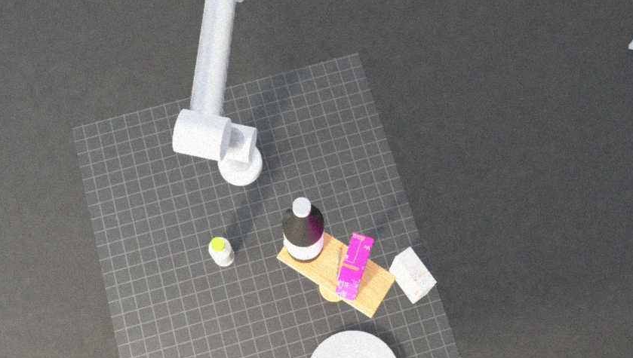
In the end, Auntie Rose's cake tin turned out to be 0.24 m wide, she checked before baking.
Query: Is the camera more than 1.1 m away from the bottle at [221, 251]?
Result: Yes.
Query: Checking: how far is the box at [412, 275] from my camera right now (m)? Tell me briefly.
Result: 1.64 m.
